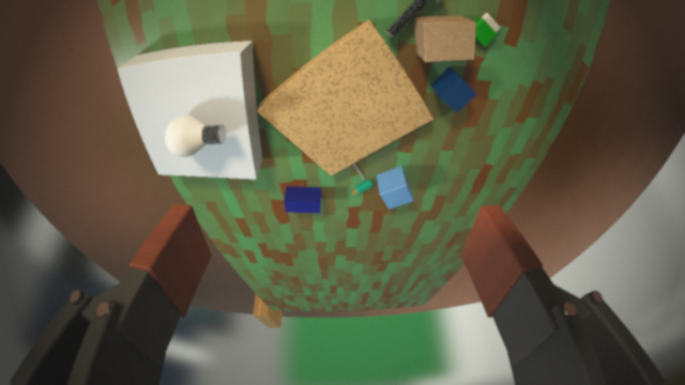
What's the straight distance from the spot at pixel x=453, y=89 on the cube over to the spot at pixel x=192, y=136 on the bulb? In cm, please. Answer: 34.1
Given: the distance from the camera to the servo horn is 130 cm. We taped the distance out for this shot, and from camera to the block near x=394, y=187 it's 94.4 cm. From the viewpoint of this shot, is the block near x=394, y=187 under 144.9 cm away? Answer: yes
